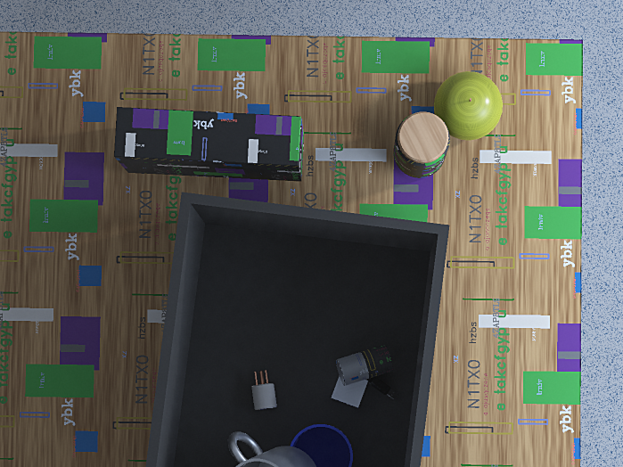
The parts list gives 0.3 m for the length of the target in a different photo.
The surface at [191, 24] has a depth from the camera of 3.2 m.
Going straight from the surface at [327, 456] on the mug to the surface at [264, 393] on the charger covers 0.1 m.
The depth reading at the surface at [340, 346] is 2.4 m.
